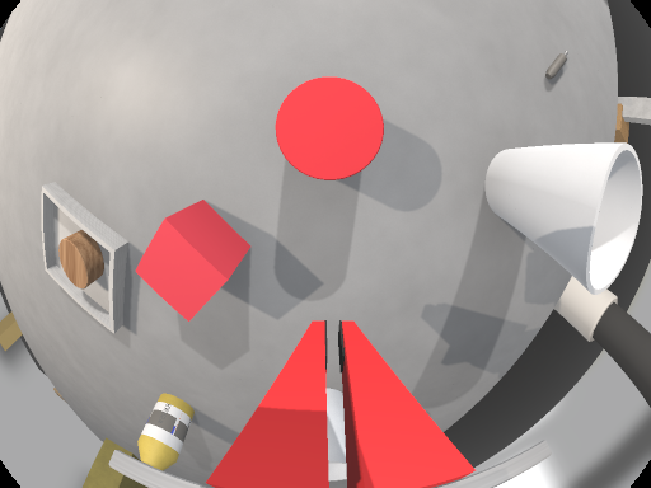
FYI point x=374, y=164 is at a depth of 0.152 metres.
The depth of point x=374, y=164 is 0.152 metres.
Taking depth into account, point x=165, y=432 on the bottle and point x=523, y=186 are 0.44 metres apart.
